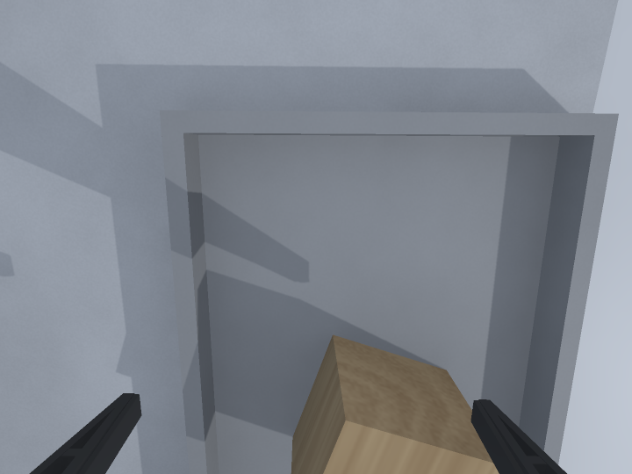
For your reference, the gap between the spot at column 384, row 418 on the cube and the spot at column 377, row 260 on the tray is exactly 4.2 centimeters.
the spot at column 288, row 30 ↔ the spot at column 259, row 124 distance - 2.9 centimeters
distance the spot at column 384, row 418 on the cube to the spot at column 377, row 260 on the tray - 4.2 centimeters
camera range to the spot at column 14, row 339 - 11.6 centimeters
